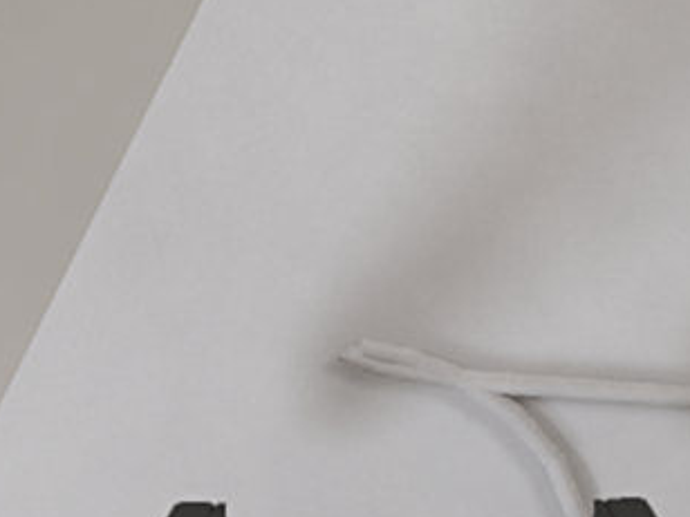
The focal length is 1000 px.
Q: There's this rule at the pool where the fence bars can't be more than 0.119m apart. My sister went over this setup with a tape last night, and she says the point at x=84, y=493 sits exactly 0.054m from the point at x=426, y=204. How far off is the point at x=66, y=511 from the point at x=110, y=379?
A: 0.018m
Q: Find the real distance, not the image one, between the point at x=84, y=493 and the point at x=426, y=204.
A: 0.054m
